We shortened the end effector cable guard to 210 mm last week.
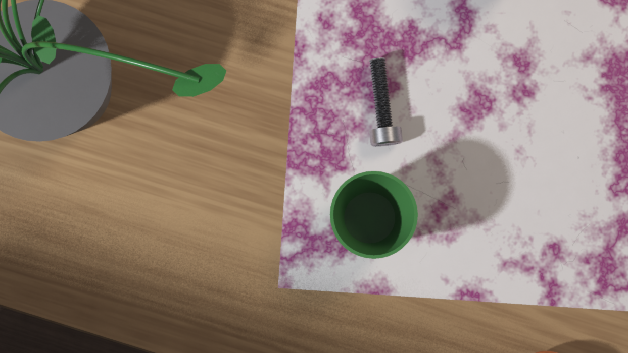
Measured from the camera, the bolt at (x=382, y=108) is 1133 mm away.
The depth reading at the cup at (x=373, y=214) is 1142 mm.
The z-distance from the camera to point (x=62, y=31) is 1046 mm.
